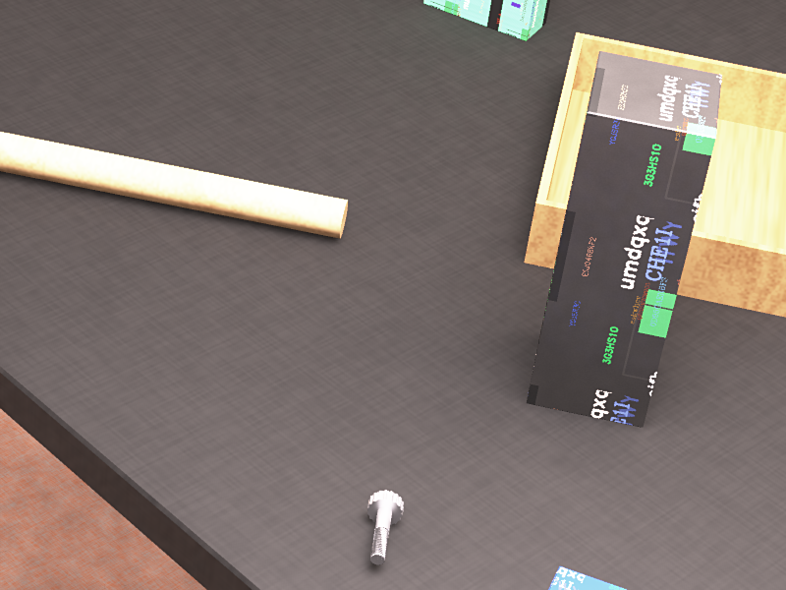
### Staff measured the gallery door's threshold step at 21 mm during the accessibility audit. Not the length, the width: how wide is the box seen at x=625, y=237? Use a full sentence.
For the box seen at x=625, y=237, the width is 69 mm.

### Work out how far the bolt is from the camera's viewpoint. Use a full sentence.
Seen from the camera, the bolt lies at a depth of 1121 mm.

